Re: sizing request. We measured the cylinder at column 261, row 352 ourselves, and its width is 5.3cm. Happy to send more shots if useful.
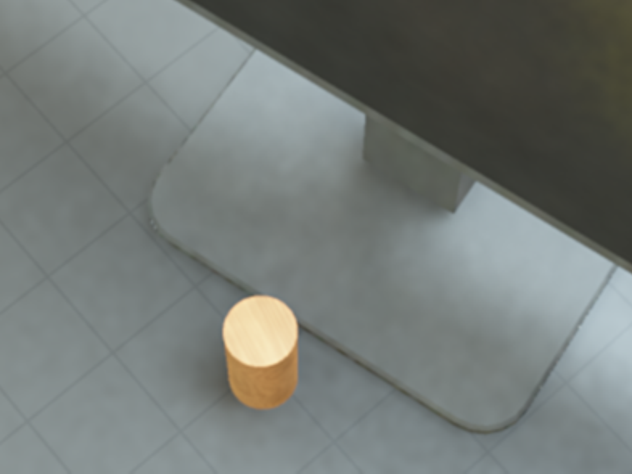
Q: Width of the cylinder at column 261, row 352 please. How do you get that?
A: Real size = 5.3 cm (as stated)
Answer: 5.3 cm
